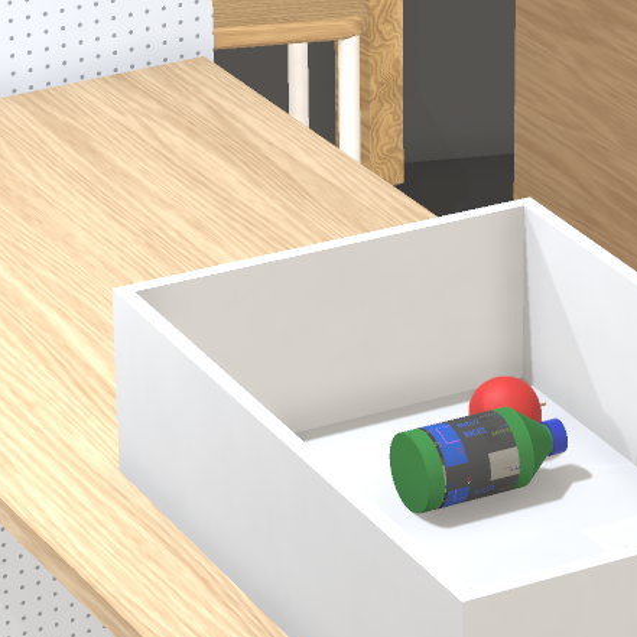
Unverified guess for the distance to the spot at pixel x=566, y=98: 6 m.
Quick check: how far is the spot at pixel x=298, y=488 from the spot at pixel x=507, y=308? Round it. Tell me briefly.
Approximately 0.5 m.

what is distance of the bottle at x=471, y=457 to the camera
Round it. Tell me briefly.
Close to 3.1 m.

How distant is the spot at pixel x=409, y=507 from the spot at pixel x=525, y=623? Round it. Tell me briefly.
Around 0.5 m, point to point.

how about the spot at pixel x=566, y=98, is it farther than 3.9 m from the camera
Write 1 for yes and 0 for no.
1

